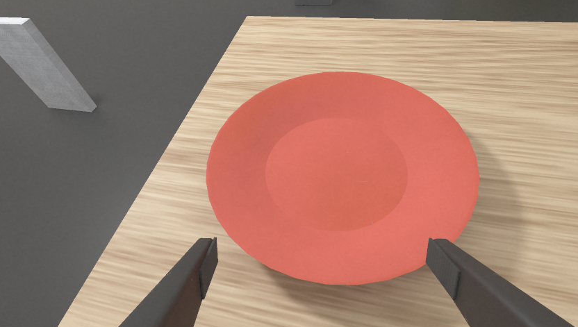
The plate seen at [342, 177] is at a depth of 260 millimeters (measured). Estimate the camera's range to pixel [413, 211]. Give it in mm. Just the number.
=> 229
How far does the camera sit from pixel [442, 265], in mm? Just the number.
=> 122
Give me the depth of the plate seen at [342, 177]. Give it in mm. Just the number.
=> 260
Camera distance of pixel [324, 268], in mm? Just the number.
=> 199
